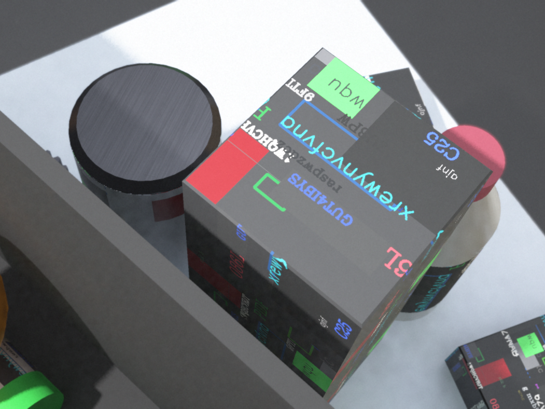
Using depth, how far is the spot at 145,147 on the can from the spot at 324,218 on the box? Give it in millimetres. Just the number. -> 119
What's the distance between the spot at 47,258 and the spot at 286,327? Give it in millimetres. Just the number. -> 103
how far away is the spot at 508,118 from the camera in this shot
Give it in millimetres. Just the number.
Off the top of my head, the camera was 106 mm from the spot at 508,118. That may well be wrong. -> 1467
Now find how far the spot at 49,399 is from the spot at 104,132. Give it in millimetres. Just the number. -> 129
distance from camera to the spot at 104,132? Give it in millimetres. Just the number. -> 348
